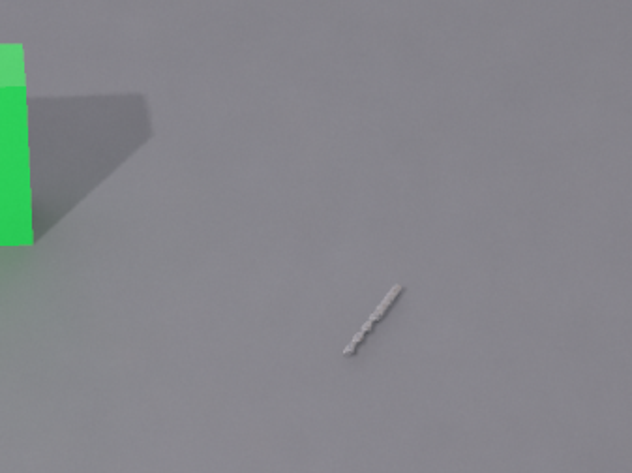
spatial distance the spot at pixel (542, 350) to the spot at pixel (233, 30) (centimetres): 34.9
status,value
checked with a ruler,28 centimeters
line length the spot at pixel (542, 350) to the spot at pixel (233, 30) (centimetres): 28
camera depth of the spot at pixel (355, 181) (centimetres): 86.8
